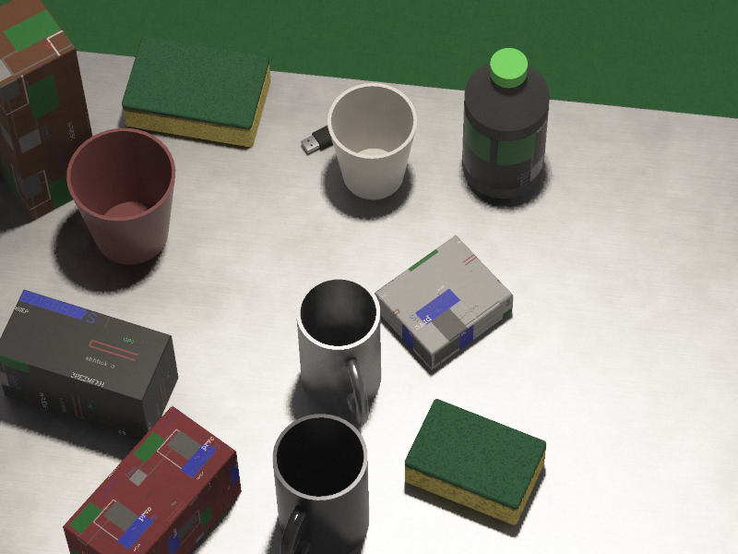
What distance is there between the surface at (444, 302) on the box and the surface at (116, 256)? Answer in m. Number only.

0.28

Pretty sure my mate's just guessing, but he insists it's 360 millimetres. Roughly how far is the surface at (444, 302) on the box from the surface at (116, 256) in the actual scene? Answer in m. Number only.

0.28

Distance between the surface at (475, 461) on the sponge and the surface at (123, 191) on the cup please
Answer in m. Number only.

0.39

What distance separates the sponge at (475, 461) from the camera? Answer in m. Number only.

2.06

